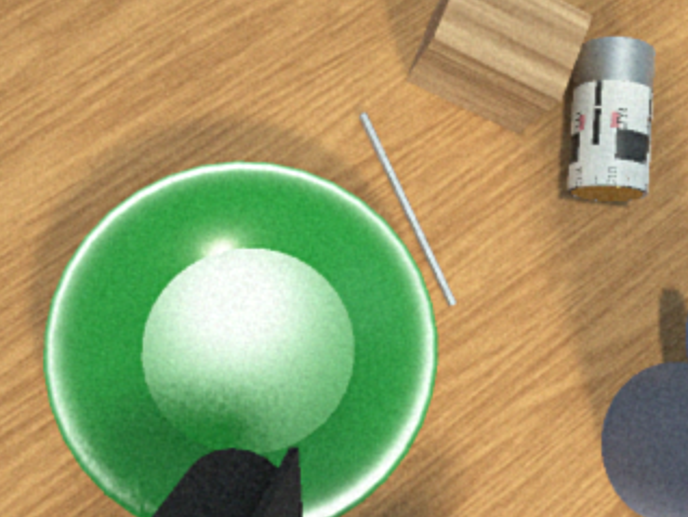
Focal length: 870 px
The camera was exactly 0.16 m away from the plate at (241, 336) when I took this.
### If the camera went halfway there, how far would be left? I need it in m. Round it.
0.08 m.

